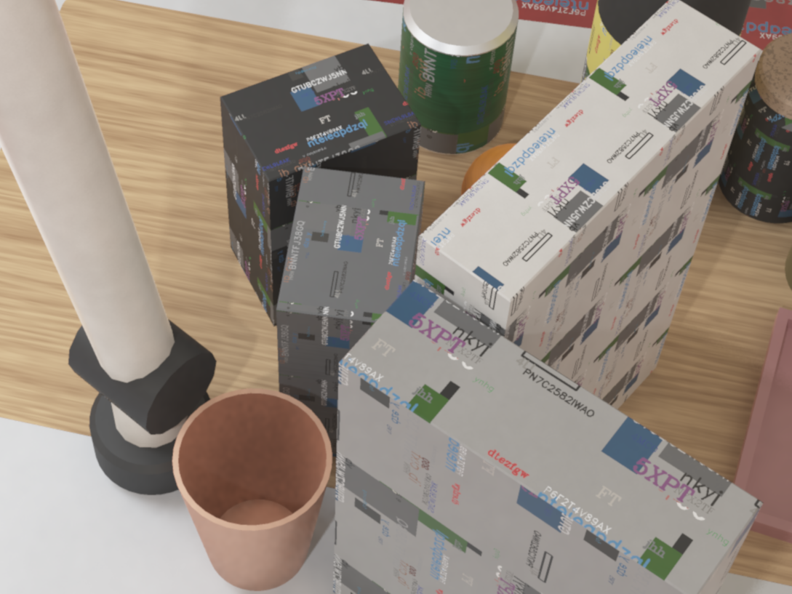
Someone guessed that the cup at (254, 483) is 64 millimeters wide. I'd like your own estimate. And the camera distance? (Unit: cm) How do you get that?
Physical size ≈ 8.2 cm
Edges: (173, 465), (320, 507)
Apparent size = sqrt((320 - 173)^2 + (507 - 465)^2) = 153 px
Focal length ≈ 1690 px
Distance = focal length * physical size / apparent size = 1690 * 8.2 / 153 = 90.6 cm
